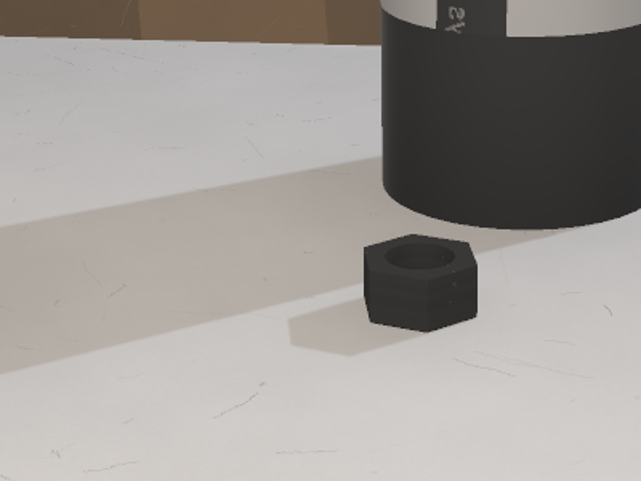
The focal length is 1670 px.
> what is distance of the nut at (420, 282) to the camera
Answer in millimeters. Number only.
290
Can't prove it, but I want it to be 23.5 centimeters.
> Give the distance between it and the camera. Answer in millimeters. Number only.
290
